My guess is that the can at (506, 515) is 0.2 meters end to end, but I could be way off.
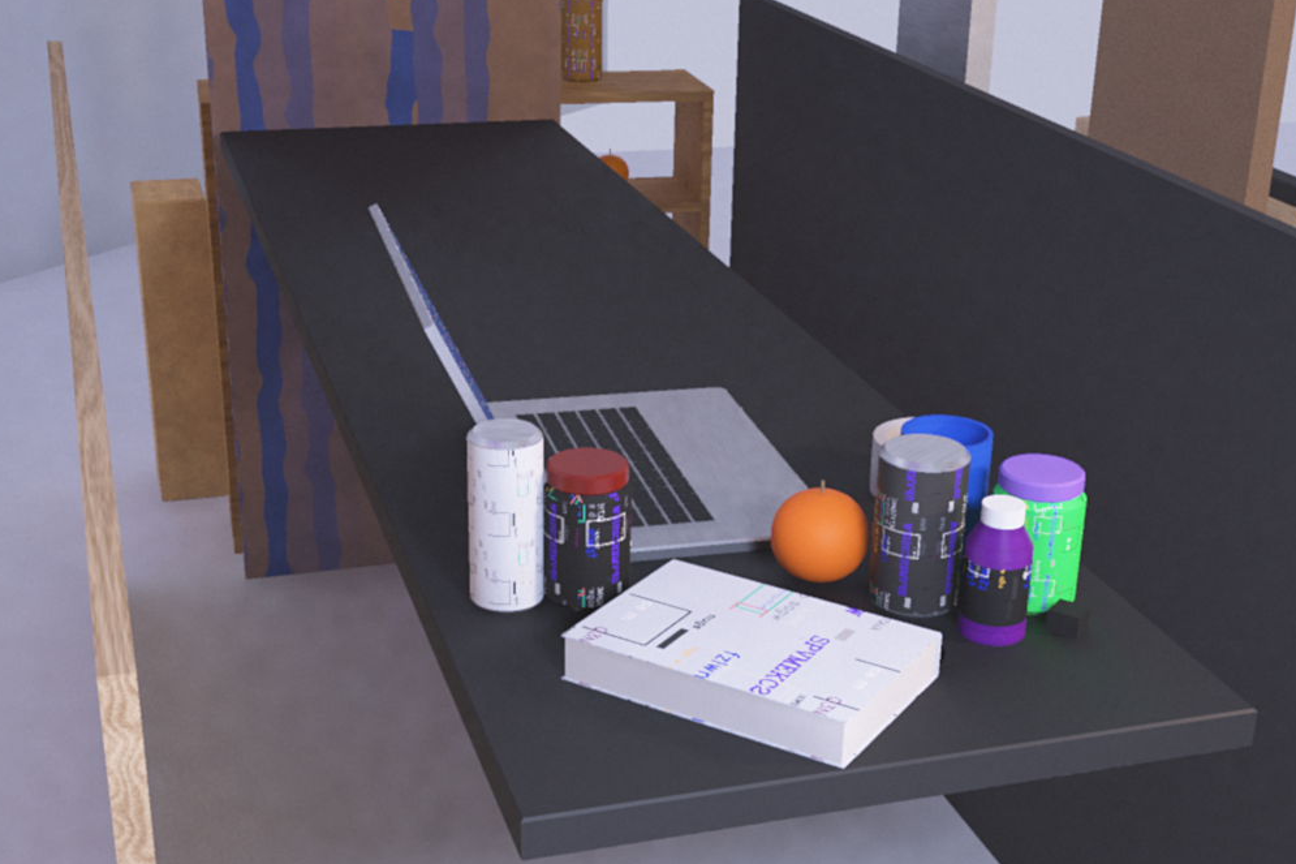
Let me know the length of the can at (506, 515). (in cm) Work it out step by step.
Depth ≈ 135.1 cm
Endpoints: (505, 418), (505, 613)
Apparent size = 613 - 418 = 195 px
Focal length ≈ 1890 px
Actual size = depth * apparent size / focal length = 135.1 * 195 / 1890 = 13.9 cm
